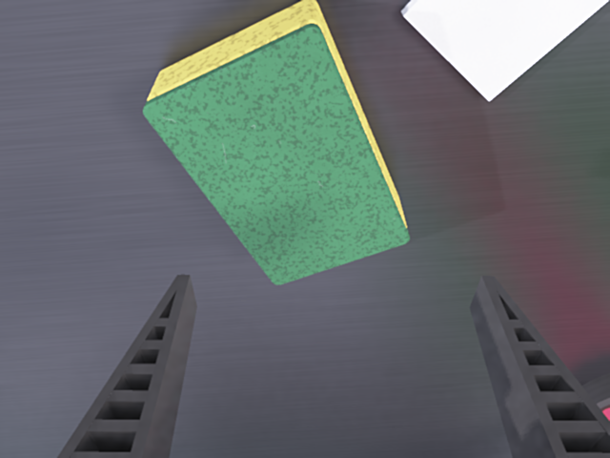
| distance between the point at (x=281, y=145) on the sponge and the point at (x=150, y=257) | 0.125m |
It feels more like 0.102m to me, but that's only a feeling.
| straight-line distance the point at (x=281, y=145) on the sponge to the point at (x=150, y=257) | 0.125m |
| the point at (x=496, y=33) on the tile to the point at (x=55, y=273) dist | 0.257m |
